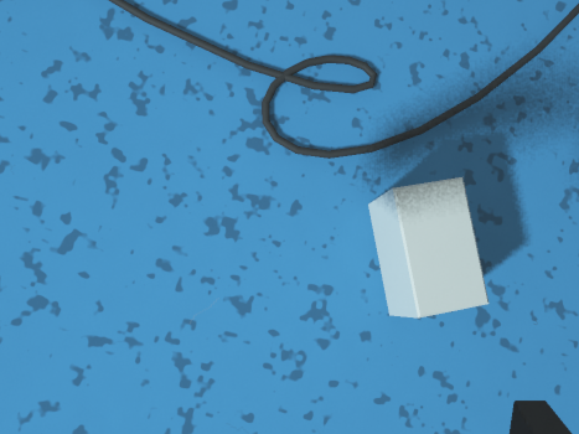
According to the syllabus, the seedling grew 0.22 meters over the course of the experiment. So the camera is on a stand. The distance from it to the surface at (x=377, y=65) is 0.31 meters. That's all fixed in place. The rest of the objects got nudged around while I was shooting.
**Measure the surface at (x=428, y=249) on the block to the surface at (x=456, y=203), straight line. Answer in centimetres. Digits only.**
2.4

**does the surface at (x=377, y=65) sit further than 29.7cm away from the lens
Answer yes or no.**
yes

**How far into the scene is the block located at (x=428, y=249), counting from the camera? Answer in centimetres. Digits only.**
25.2

